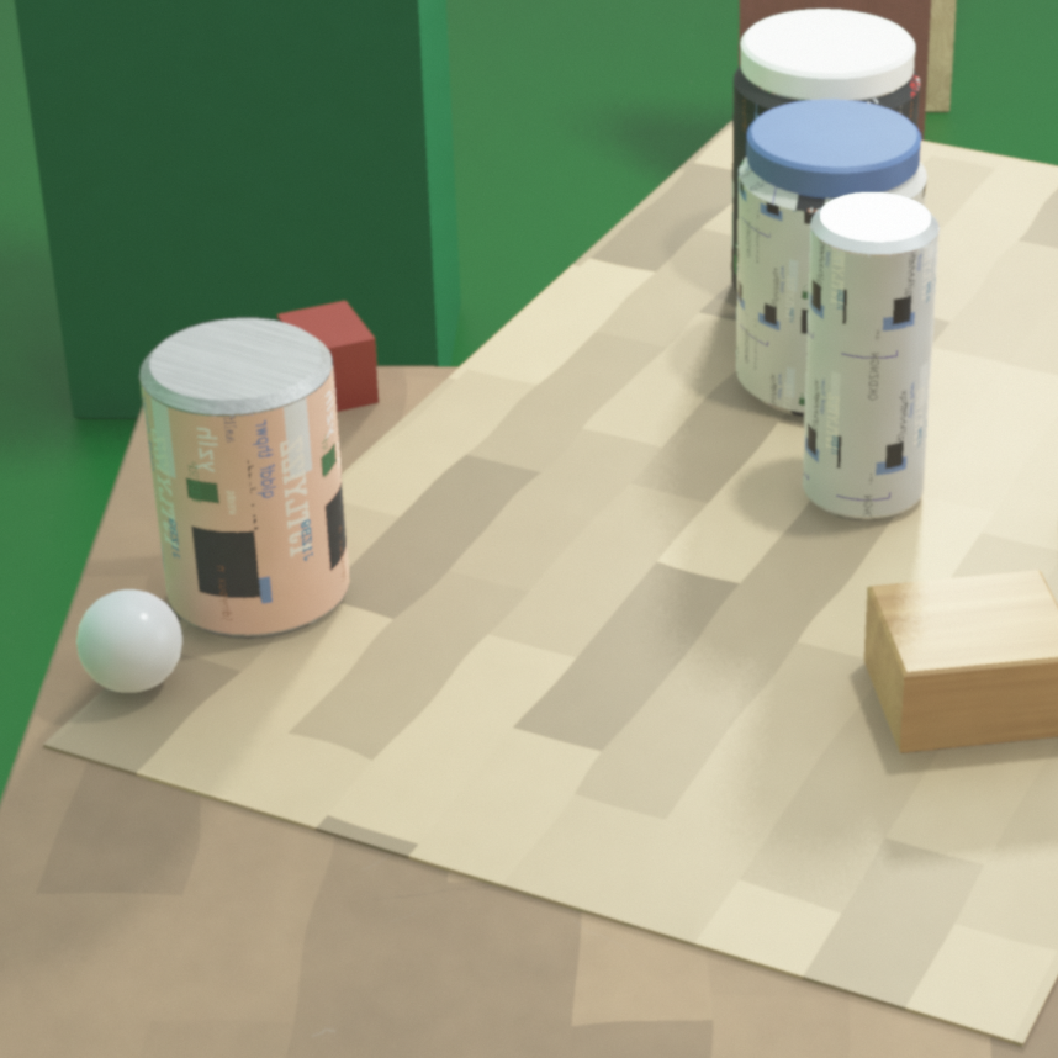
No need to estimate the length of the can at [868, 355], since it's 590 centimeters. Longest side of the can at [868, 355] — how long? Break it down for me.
590 centimeters can't be right, so I'll go by the picture.
Depth: about 112.2 cm
Endpoints: (864, 521), (876, 194)
Apparent size = sqrt((876 - 864)^2 + (521 - 194)^2) = 327 px
Focal length: about 2660 px
Real size = depth * apparent size / focal length = 112.2 * 327 / 2660 = 13.8 cm
